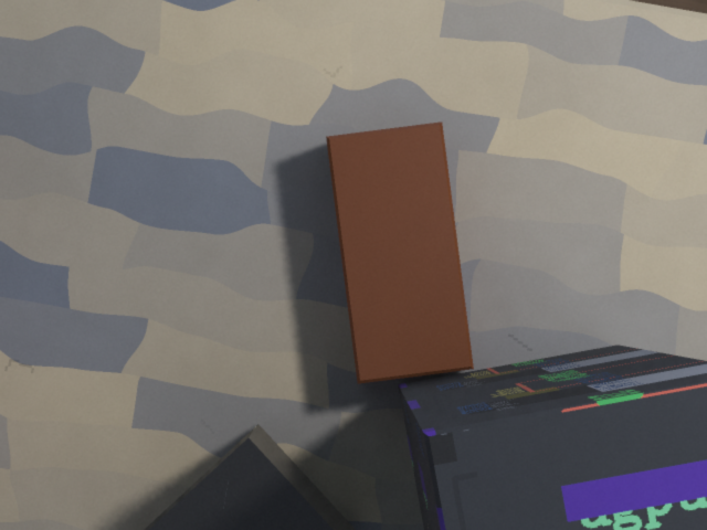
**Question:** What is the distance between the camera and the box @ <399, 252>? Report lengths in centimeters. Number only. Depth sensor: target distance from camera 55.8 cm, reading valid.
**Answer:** 55.8

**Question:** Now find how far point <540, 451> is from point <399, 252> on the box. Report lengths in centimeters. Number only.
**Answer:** 18.7

